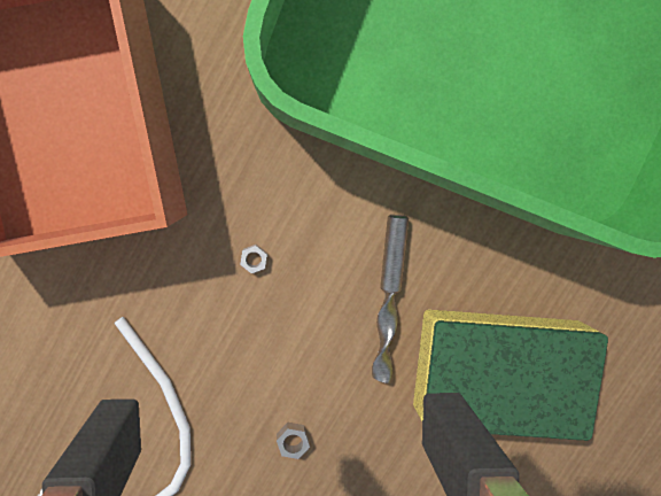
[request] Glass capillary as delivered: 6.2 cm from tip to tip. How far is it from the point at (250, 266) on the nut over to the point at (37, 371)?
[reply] 13.1 cm
